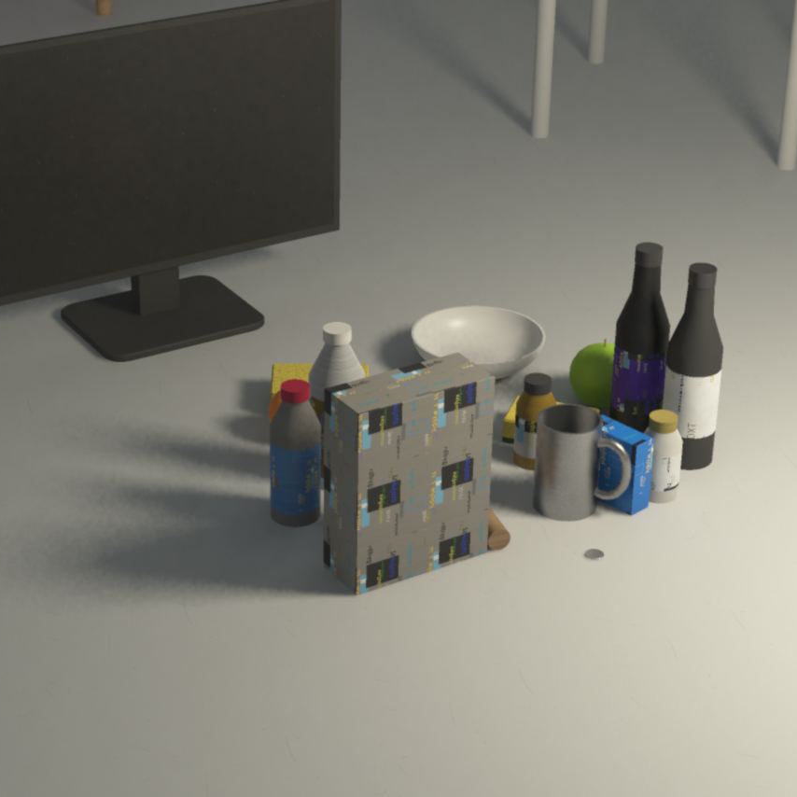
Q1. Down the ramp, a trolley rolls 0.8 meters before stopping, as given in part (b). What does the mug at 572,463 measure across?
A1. Approximately 0.1 meters.

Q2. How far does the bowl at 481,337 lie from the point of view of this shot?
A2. Approximately 2.62 meters.

